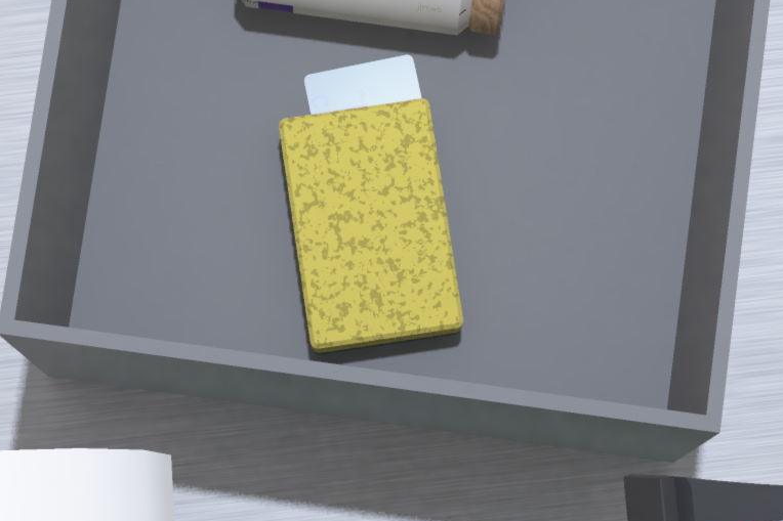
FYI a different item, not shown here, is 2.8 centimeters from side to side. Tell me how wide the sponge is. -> 7 centimeters, roughly.
